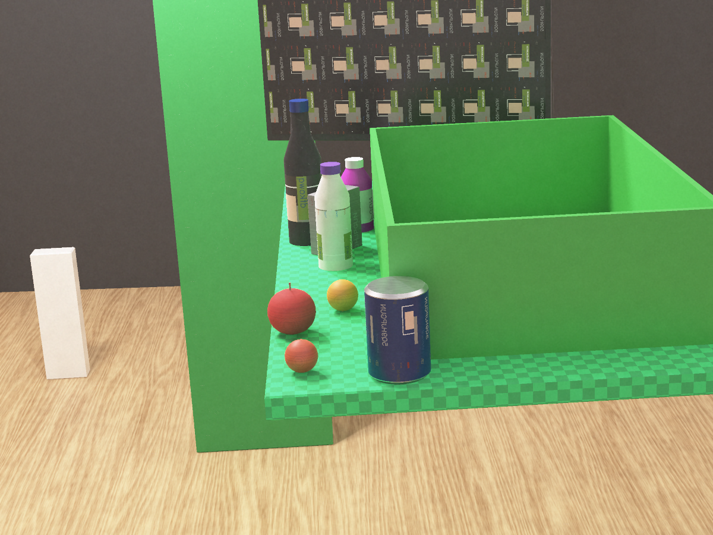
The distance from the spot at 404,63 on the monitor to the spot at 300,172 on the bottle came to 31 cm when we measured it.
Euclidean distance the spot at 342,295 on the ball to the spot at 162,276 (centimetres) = 306
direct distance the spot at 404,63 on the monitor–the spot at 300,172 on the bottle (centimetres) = 31
